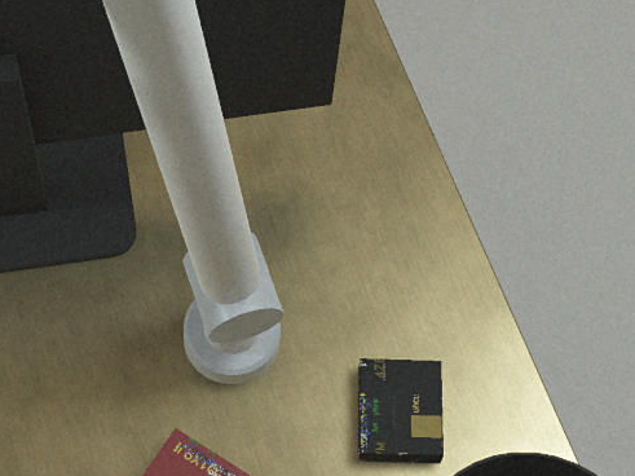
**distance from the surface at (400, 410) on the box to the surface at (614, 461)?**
3.1 ft

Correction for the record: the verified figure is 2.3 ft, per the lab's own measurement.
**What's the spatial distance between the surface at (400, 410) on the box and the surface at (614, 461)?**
2.3 ft

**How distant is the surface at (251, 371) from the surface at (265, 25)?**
0.8 ft

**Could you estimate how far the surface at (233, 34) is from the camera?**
3.6 ft

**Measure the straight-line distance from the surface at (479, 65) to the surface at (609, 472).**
1.6 ft

